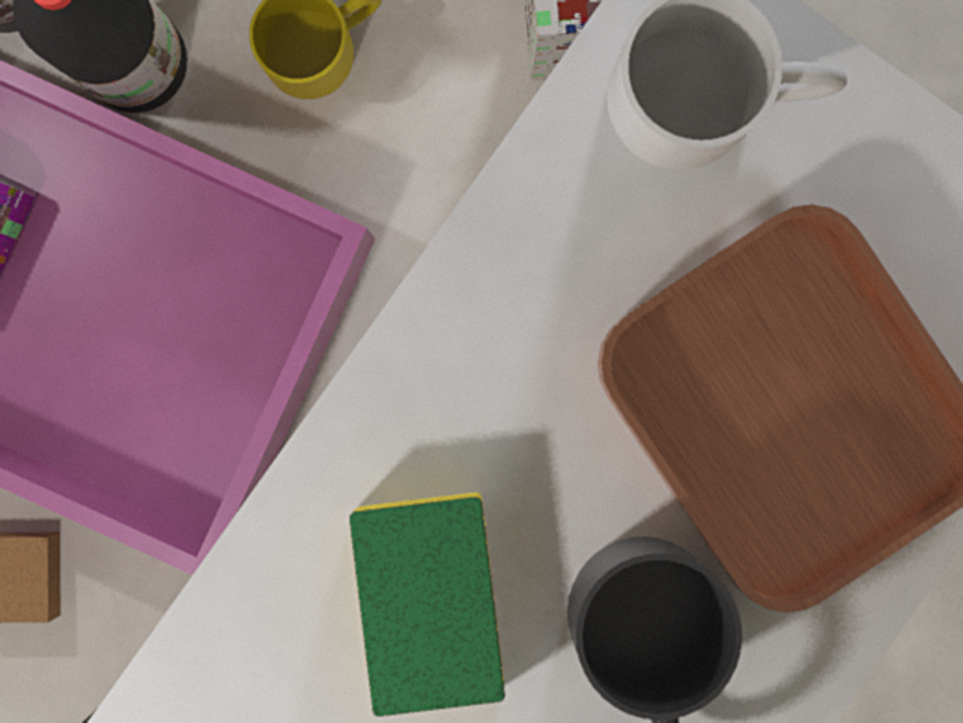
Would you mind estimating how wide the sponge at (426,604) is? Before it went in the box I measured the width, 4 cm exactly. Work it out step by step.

Physical size = 4.0 cm (given)
No estimate is needed, so the answer is 4.0 cm.
